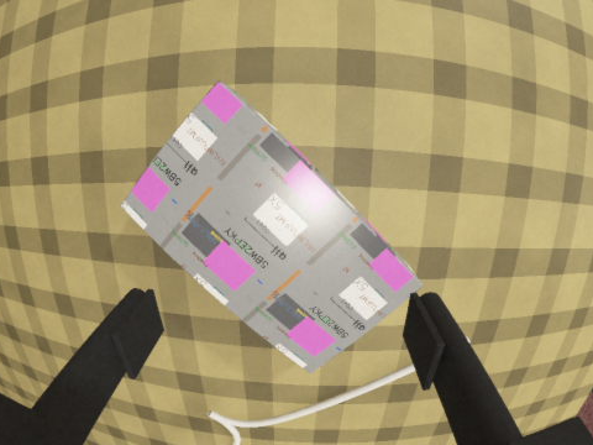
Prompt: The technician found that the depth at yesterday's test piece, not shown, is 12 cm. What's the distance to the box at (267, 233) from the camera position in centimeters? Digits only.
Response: 15.2

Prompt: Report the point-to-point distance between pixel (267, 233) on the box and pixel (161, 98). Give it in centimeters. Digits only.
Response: 10.4

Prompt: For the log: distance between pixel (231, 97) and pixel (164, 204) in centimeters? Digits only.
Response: 6.3

